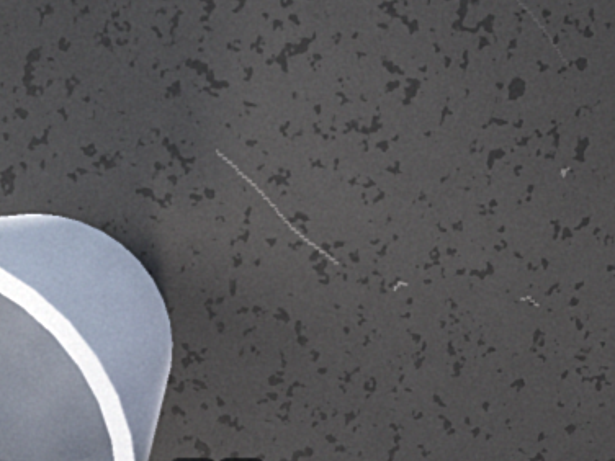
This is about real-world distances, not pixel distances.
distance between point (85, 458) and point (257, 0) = 14.2 centimeters.
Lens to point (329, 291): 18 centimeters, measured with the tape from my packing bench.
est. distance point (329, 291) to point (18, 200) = 9.8 centimeters.
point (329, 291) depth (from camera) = 18 centimeters.
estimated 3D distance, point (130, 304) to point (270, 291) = 5.9 centimeters.
